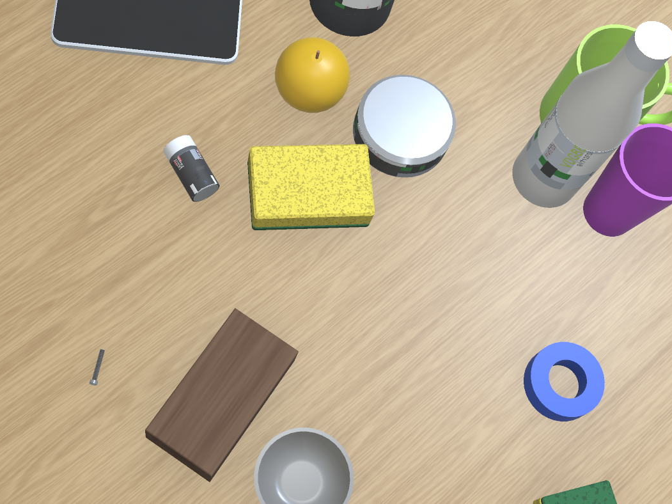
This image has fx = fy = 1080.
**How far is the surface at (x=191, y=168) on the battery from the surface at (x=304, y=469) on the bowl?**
25.8 centimeters

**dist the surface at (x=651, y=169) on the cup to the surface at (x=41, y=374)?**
52.6 centimeters

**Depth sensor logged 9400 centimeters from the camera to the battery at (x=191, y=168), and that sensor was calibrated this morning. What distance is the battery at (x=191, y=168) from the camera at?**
That 9400 centimeters doesn't fit this picture. I'd estimate 87.9 centimeters.

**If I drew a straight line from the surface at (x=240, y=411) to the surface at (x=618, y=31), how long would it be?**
44.6 centimeters

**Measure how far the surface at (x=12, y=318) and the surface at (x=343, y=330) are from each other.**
26.2 centimeters

